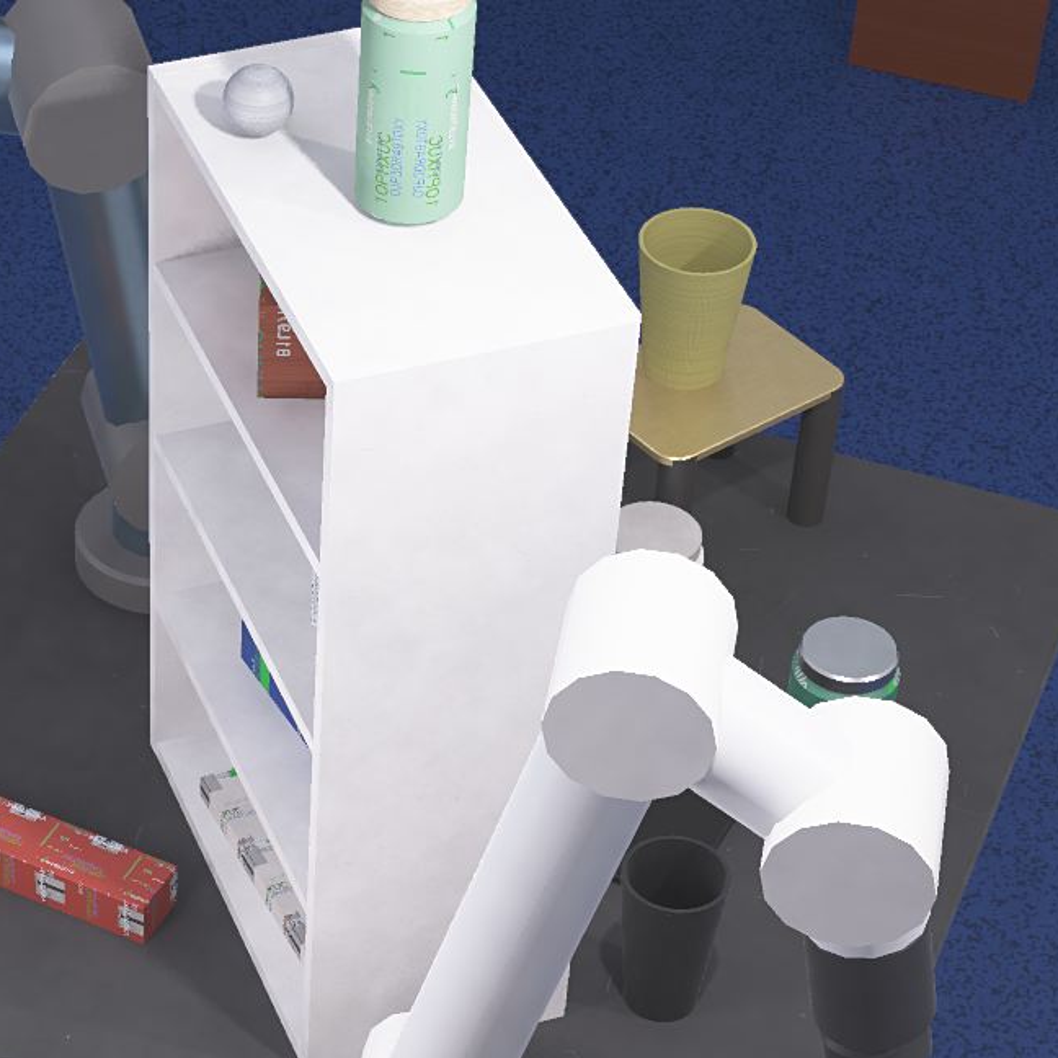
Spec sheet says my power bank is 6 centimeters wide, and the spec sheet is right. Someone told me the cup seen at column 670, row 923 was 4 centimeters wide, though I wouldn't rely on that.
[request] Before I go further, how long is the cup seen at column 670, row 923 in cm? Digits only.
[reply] 12
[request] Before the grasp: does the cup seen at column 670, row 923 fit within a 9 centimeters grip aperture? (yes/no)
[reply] Yes.
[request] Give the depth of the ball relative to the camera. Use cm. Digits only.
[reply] 212
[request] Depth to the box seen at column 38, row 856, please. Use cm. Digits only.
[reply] 246
